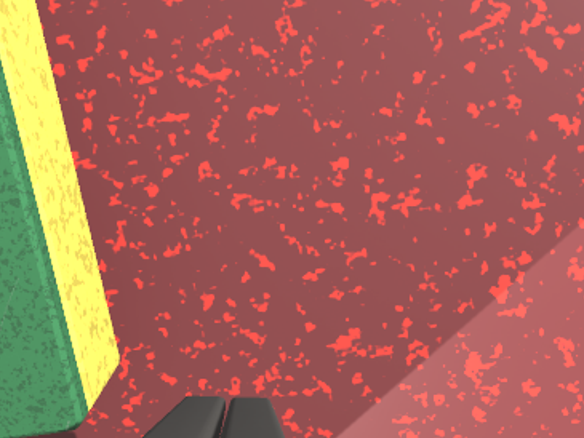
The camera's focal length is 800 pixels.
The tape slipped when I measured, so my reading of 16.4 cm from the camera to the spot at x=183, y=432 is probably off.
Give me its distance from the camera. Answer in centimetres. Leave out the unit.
12.1

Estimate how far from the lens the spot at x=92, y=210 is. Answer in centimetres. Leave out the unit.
18.9

